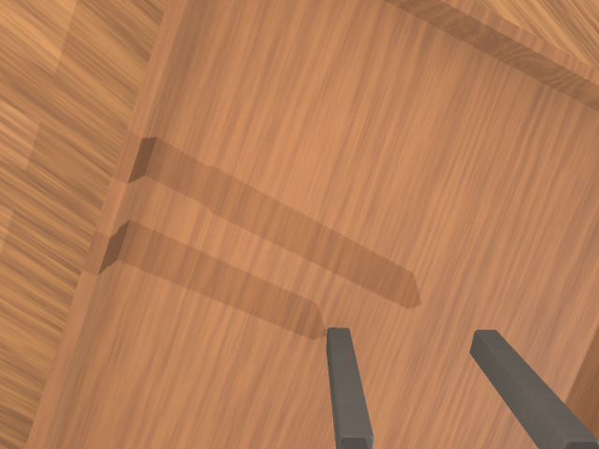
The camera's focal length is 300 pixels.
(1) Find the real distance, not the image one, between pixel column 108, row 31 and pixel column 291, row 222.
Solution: around 3.3 in
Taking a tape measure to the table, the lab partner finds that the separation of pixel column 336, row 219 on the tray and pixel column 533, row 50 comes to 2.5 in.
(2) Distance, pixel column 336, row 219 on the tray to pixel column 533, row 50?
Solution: 2.5 in
